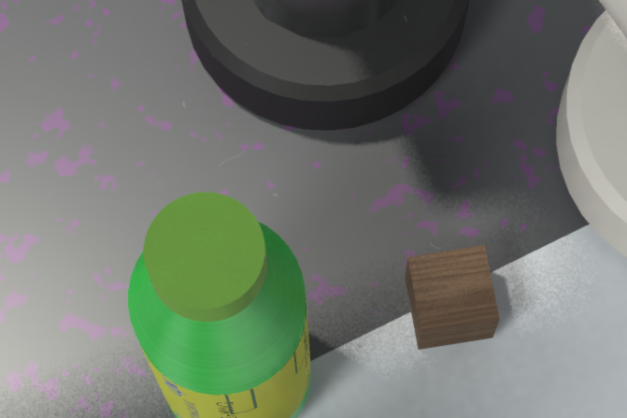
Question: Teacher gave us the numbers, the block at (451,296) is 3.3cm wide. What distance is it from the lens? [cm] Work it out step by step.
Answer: Physical size ≈ 3.3 cm (your figure)
Opposite edges: (410, 304), (493, 290)
Size in pixels = √((493 - 410)² + (304 - 290)²) = 84 px
Focal length ≈ 1740 px
Distance from the camera = focal length · physical size / size in pixels = 1740 · 3.3 / 84 = 68.4 cm
